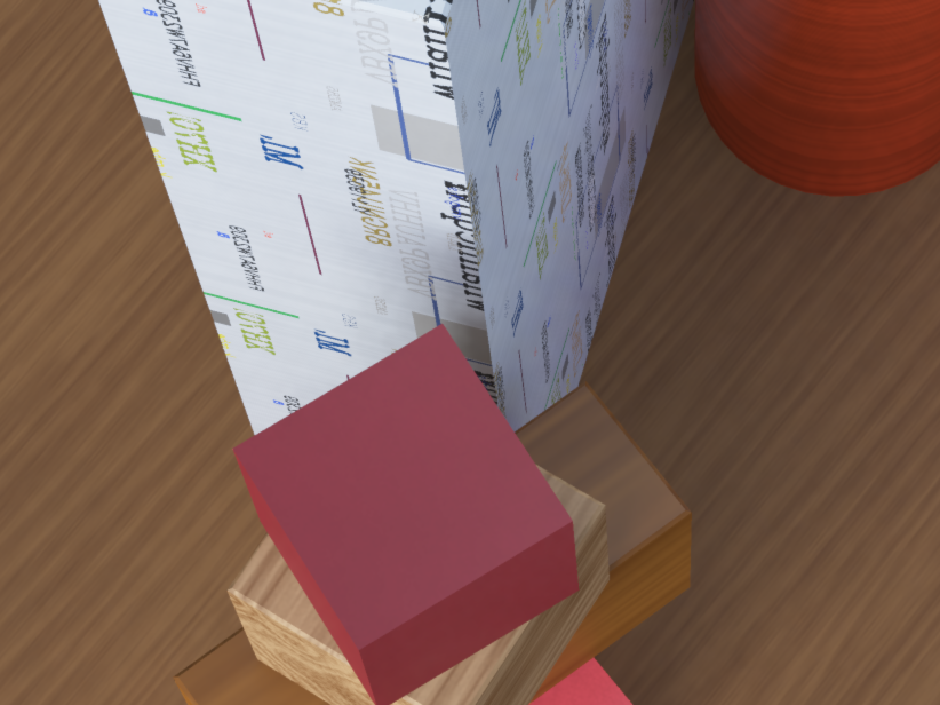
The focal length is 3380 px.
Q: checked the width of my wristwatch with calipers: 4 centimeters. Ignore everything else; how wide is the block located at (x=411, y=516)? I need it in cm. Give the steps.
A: Distance from the camera: about 54.1 cm
Opposite edges: (299, 583), (523, 448)
Apparent span = sqrt((523 - 299)^2 + (583 - 448)^2) = 262 px
True span = distance from the camera * apparent span / focal length = 54.1 * 262 / 3380 = 4.2 cm
